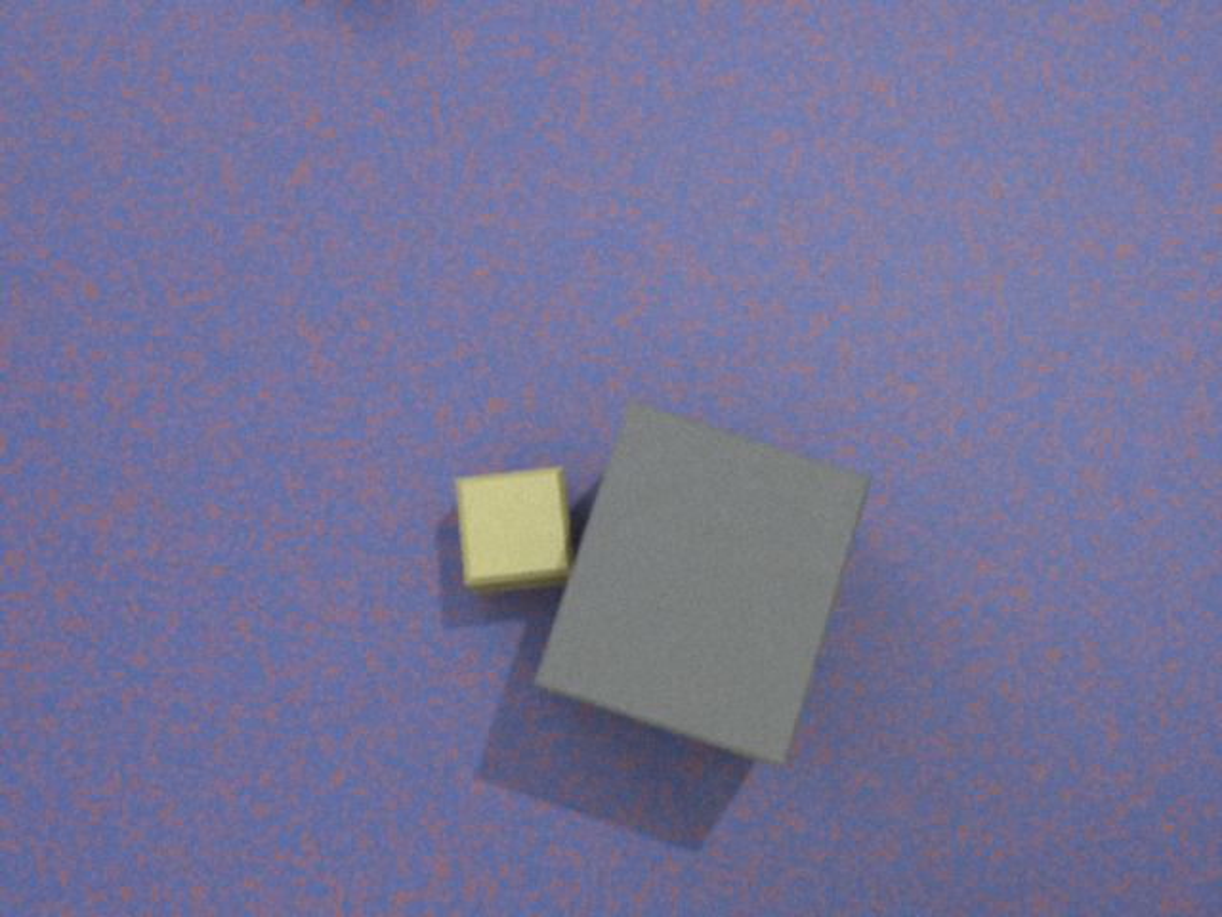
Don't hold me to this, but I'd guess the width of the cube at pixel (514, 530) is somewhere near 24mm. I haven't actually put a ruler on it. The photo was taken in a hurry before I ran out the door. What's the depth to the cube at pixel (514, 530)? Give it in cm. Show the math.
Real span ≈ 2.4 cm
Edges: (462, 536), (570, 524)
Span in pixels = √((570 − 462)² + (536 − 524)²) = 109 px
Focal length ≈ 1440 px
Depth = focal length × real span ÷ span in pixels = 1440 × 2.4 ÷ 109 = 31.7 cm
